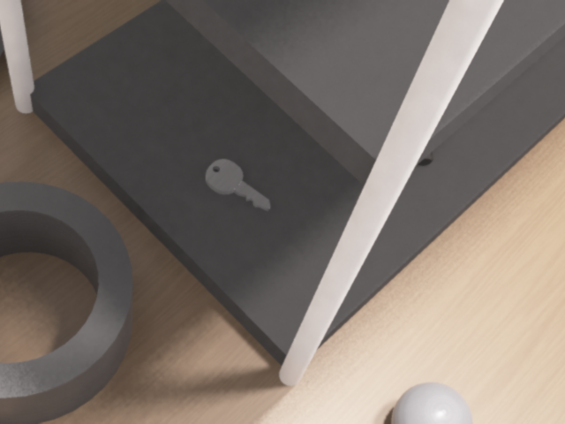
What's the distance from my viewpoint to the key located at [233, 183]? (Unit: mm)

502 mm.

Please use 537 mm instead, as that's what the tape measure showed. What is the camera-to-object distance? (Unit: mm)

537 mm.

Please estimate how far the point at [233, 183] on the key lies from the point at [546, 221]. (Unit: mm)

201 mm.

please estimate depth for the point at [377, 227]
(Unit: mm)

339 mm.

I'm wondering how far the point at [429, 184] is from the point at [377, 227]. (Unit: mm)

230 mm.

